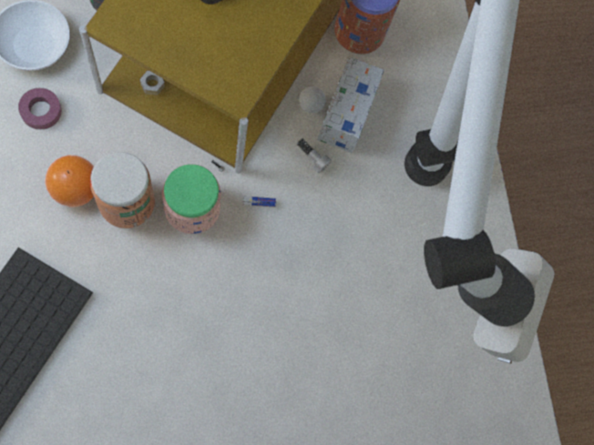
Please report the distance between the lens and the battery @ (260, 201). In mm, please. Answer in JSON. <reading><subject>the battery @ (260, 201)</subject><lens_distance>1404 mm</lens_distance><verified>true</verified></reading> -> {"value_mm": 1404}
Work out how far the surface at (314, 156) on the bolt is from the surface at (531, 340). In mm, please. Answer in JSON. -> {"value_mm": 499}
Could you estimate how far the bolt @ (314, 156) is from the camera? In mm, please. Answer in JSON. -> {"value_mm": 1425}
